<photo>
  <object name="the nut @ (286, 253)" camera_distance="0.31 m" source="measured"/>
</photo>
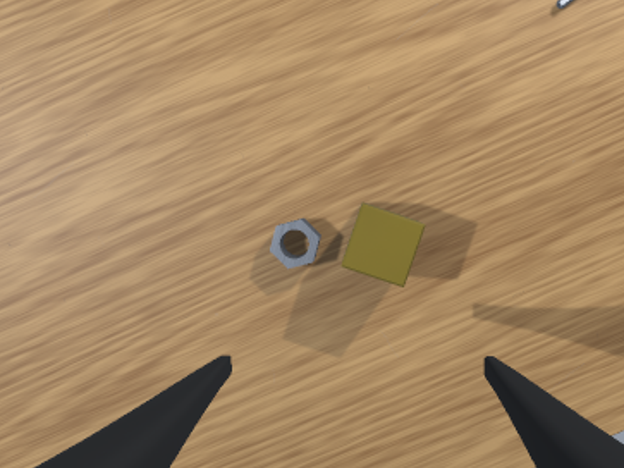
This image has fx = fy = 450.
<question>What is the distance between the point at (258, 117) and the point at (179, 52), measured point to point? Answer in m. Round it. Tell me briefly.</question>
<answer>Going straight from the point at (258, 117) to the point at (179, 52) covers 0.07 m.</answer>
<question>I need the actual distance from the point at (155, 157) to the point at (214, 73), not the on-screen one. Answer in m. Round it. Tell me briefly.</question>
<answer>Measured in 3D, the distance from the point at (155, 157) to the point at (214, 73) is 0.07 m.</answer>
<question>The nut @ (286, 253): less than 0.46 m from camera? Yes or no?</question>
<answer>Yes.</answer>
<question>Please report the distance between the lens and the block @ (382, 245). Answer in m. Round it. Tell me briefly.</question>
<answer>The depth of the block @ (382, 245) is 0.27 m.</answer>
